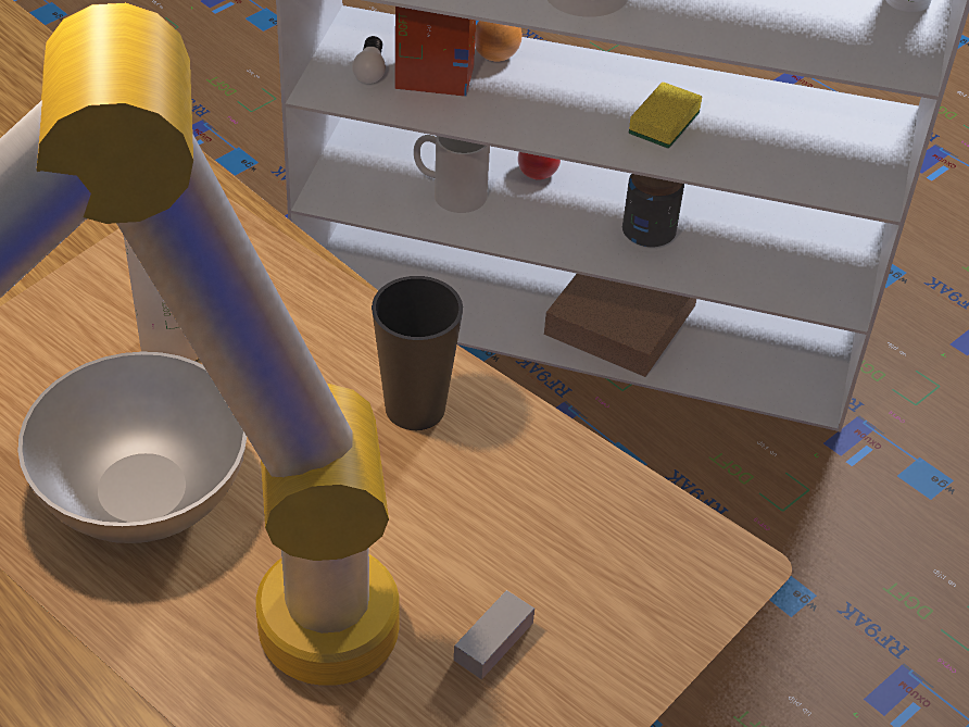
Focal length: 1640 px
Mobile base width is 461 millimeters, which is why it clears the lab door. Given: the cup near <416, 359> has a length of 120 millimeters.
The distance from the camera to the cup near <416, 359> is 1201 millimeters.
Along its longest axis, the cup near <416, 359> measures 120 millimeters.
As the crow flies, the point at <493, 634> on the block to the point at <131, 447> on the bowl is 321 millimeters.
